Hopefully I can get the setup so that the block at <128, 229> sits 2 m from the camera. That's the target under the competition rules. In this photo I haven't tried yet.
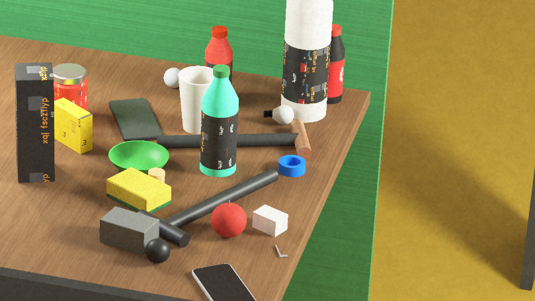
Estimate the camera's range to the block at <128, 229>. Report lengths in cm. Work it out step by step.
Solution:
True span: about 9.8 cm
Opposite edges: (100, 221), (155, 238)
Apparent span = sqrt((155 - 100)^2 + (238 - 221)^2) = 58 px
Focal length: about 2090 px
Distance = focal length * true span / apparent span = 2090 * 9.8 / 58 = 353.1 cm
